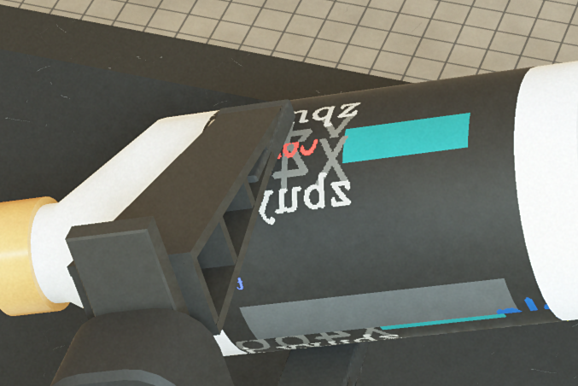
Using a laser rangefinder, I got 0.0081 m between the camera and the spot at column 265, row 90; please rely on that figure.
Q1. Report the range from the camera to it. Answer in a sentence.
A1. Roughly 0.785 m. The 0.0081 m figure must have the wrong number or unit.

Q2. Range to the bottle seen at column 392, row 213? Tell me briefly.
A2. 0.688 m, roughly.

